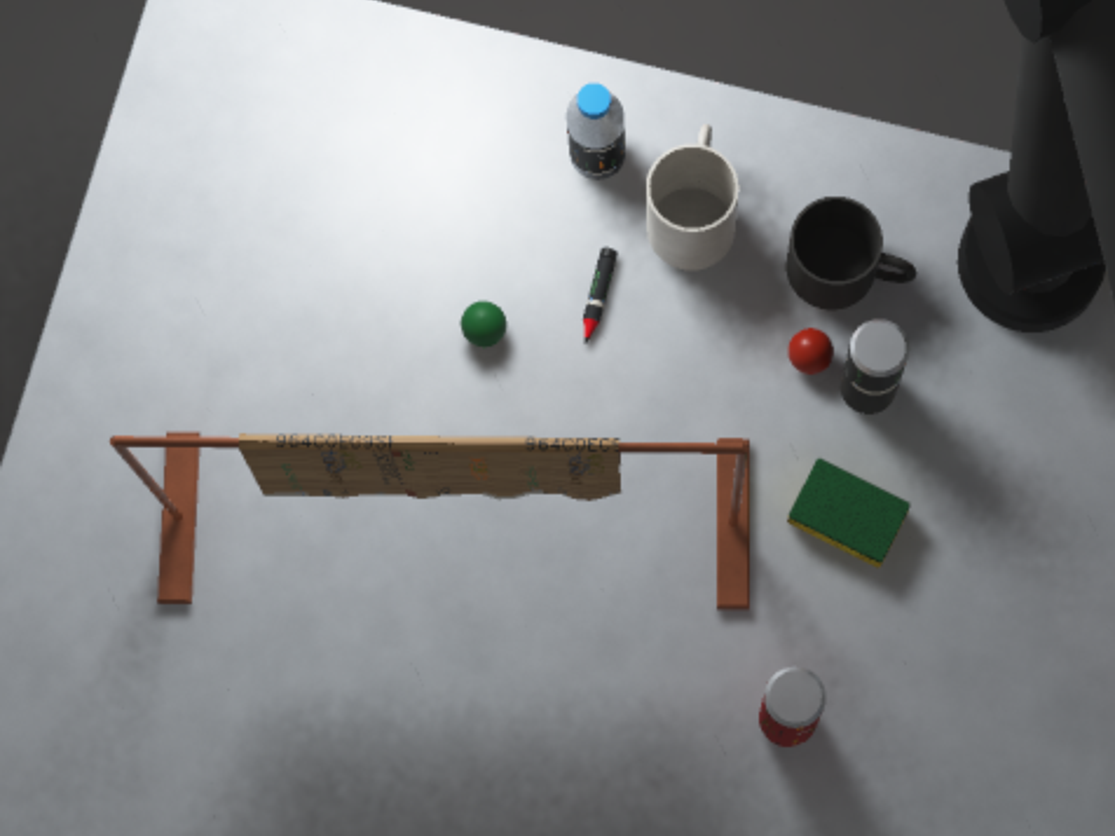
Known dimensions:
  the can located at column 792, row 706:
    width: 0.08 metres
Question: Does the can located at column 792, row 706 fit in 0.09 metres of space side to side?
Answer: yes

